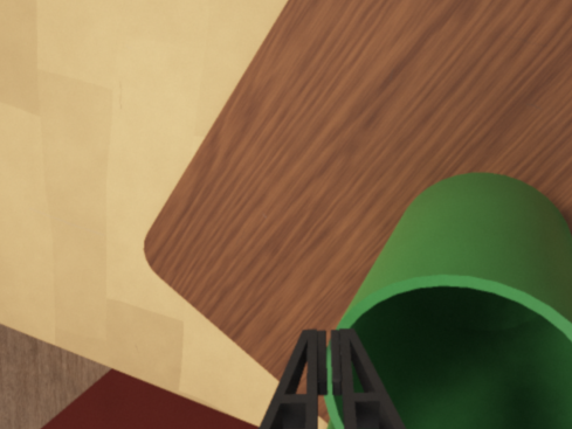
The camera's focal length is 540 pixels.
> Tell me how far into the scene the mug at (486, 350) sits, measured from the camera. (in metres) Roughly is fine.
0.22m
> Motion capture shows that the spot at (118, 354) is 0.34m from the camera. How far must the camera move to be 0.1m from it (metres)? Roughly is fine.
0.24m
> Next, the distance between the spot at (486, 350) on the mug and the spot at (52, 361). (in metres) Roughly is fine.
1.75m
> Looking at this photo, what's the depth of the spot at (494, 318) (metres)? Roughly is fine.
0.23m
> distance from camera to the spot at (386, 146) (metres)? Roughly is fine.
0.23m
